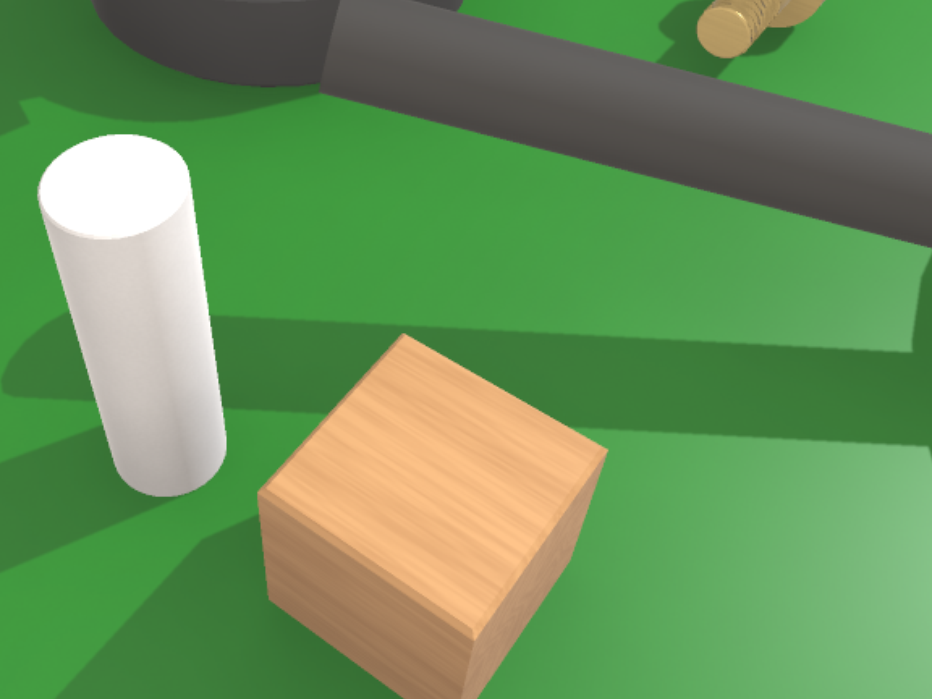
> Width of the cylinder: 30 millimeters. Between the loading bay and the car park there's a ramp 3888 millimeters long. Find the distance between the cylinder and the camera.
That's 233 millimeters.
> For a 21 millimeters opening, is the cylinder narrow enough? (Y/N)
N
